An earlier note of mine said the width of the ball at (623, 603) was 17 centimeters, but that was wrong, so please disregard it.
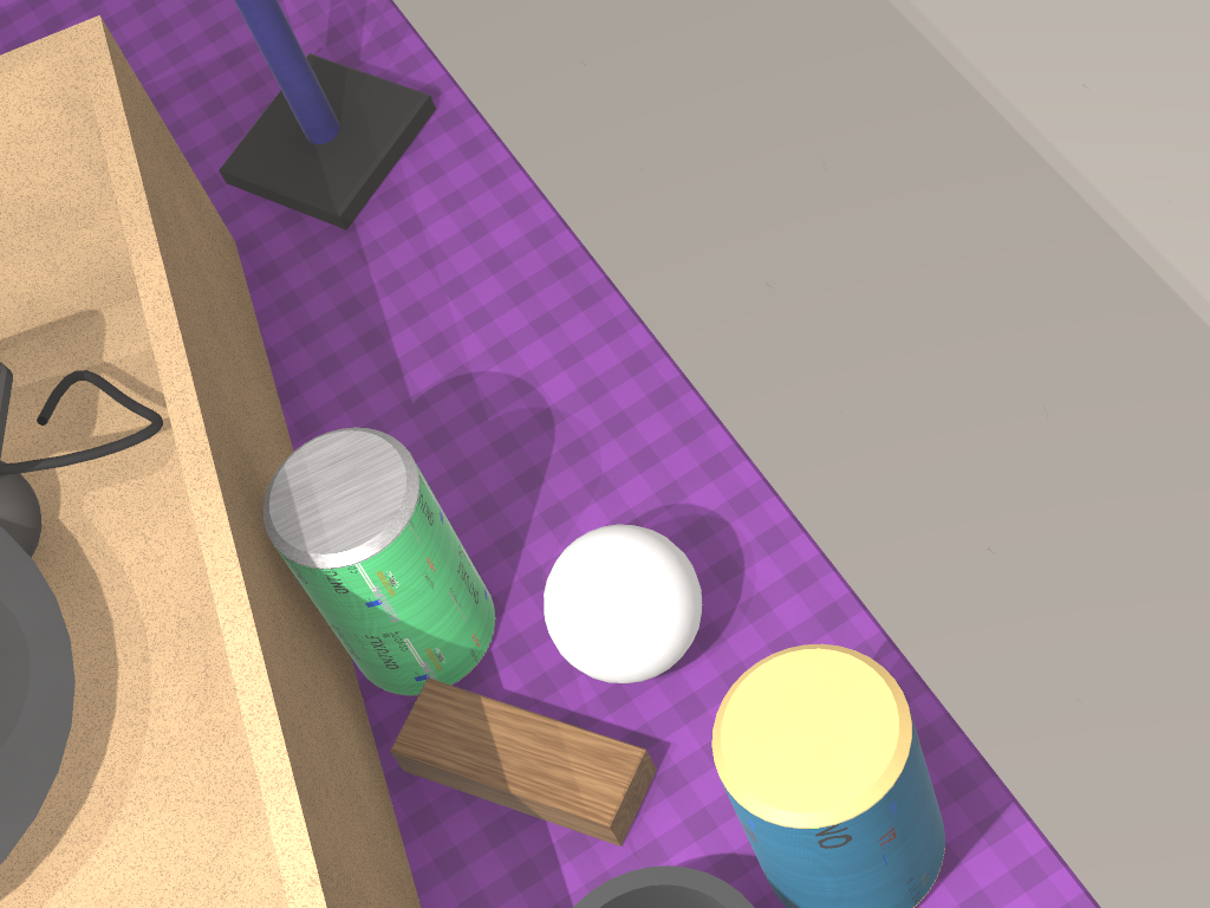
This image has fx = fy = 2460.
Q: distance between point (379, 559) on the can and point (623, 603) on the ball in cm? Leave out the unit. 10.1
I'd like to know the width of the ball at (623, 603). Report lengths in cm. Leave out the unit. 6.5
